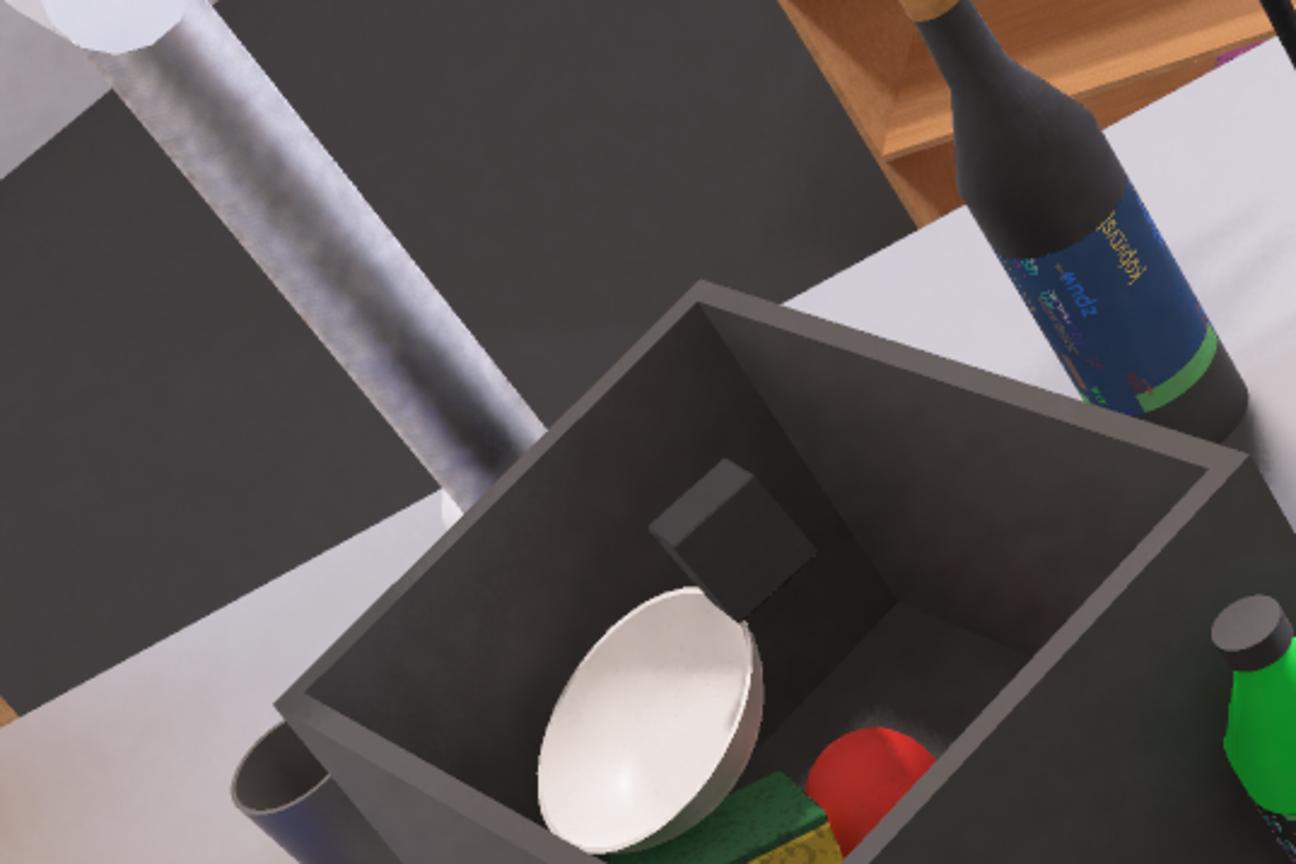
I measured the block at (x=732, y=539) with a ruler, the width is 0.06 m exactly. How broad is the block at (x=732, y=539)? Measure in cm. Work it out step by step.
True size ≈ 6.0 cm (from the question)
There's nothing to calculate: the width is 6.0 cm.
